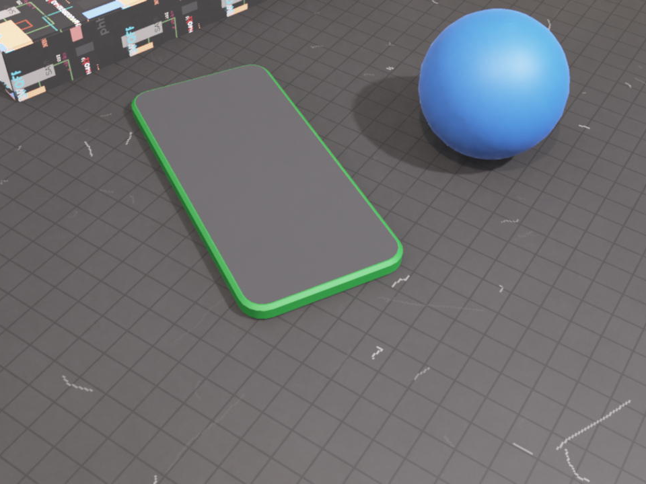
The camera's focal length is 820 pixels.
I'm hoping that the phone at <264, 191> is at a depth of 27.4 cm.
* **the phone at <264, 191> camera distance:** 35.7 cm
